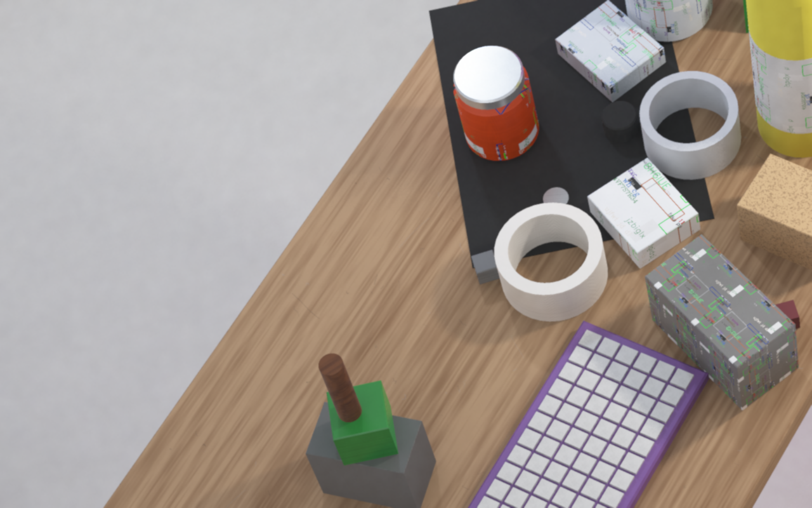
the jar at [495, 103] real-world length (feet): 0.4
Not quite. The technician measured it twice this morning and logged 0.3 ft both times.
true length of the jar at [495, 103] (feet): 0.3
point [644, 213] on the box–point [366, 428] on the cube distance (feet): 1
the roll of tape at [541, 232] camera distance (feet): 6
